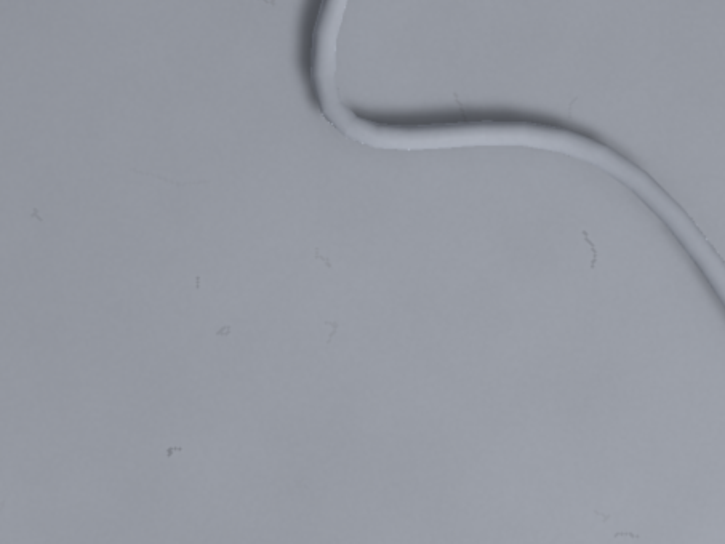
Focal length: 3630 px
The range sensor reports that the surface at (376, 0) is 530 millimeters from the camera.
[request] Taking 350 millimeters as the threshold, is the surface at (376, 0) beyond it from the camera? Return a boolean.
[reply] True
